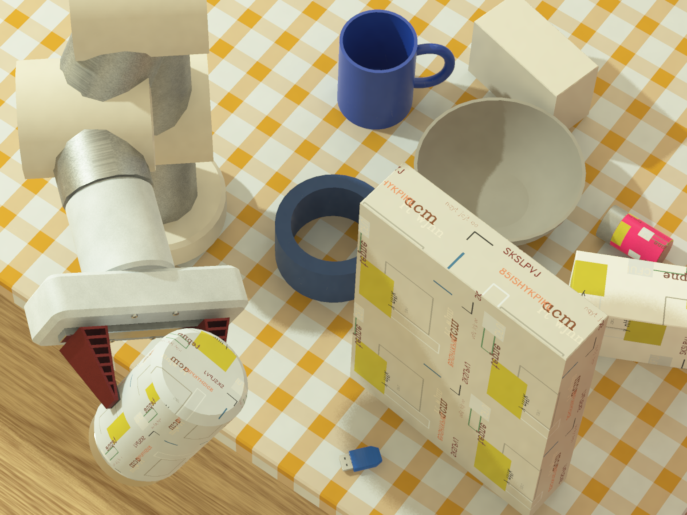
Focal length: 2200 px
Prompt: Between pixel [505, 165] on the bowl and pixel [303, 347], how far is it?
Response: 0.26 m

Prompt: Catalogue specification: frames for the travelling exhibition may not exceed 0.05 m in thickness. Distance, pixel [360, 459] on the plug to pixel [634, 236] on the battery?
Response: 0.32 m

